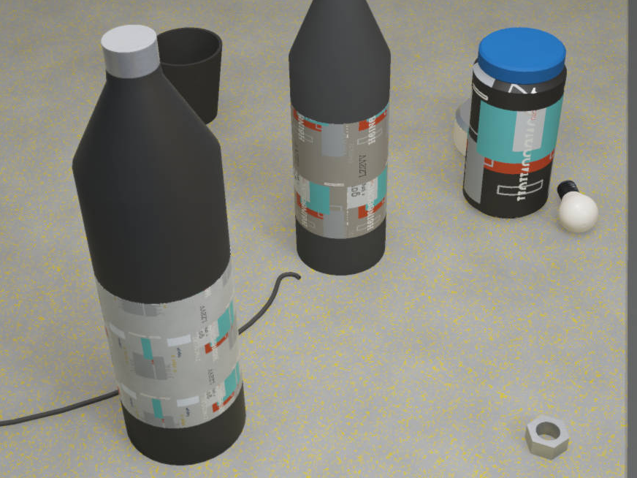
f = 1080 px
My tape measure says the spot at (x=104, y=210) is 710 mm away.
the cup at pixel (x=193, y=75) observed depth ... 1195 mm
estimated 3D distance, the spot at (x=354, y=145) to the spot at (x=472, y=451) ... 281 mm
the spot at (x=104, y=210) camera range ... 710 mm
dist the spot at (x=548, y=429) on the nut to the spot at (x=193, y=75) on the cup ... 561 mm
